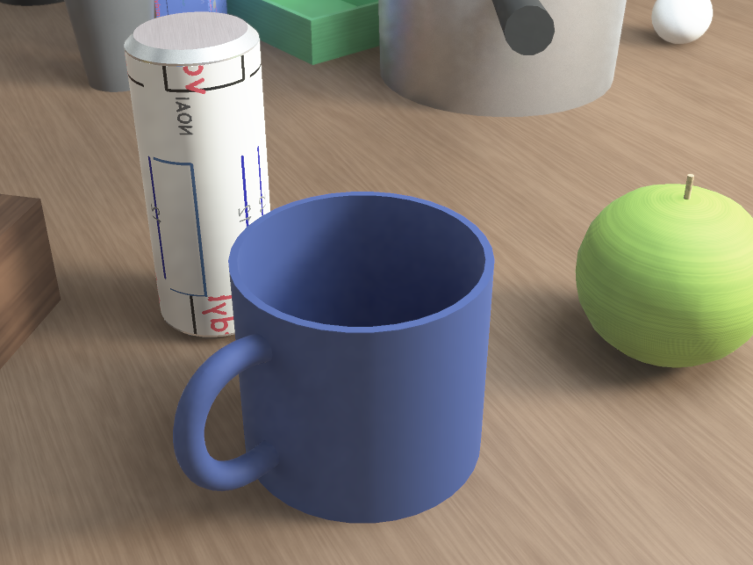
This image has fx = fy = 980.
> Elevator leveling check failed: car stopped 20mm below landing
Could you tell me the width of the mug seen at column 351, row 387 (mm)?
90
